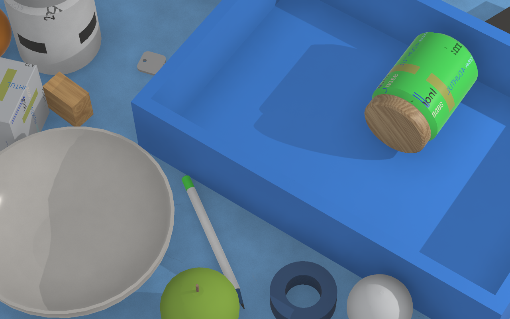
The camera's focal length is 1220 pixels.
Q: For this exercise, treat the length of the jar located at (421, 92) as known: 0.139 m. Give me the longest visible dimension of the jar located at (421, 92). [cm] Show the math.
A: Physical size = 13.9 cm (given)
So the length is 13.9 cm.
